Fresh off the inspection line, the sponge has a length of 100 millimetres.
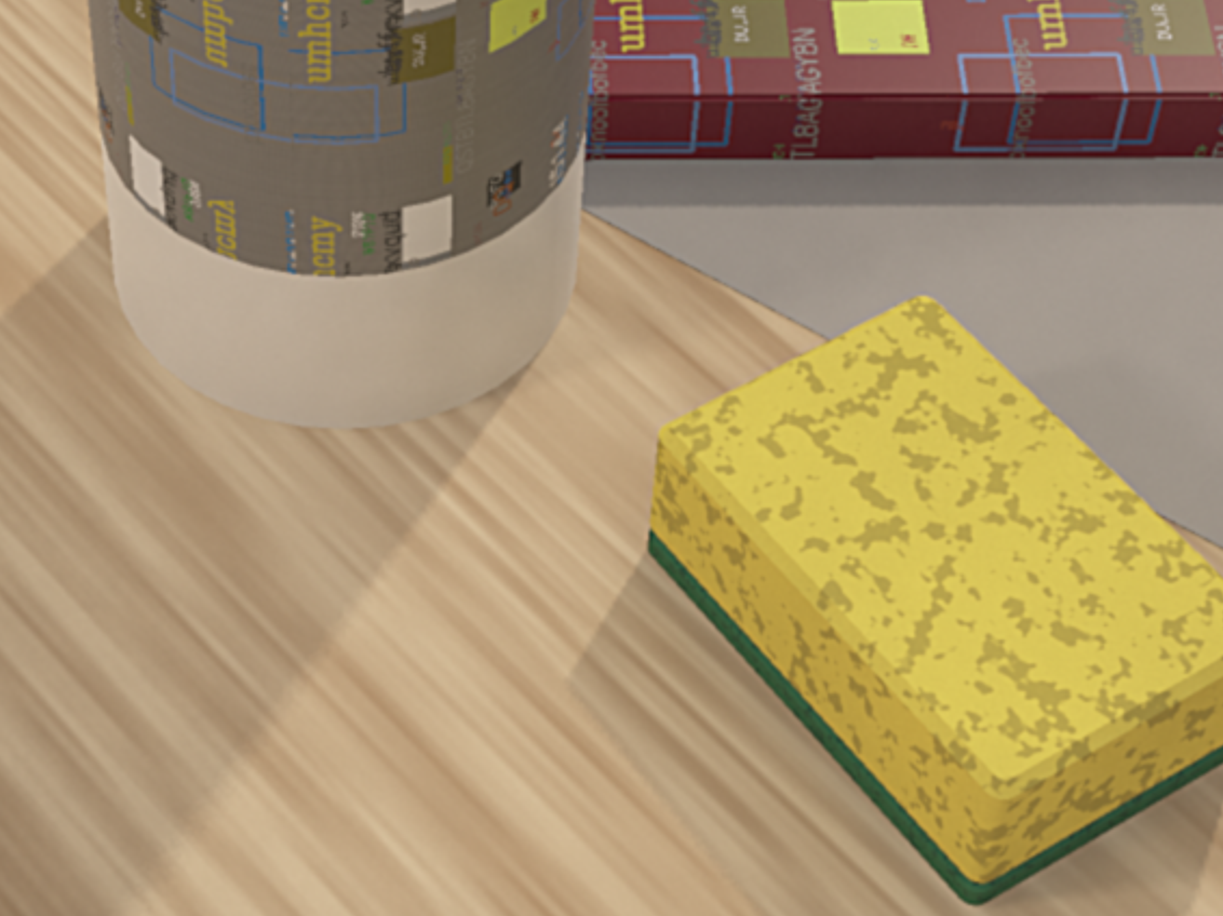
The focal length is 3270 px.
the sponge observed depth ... 549 millimetres.
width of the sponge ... 69 millimetres.
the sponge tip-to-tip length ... 100 millimetres.
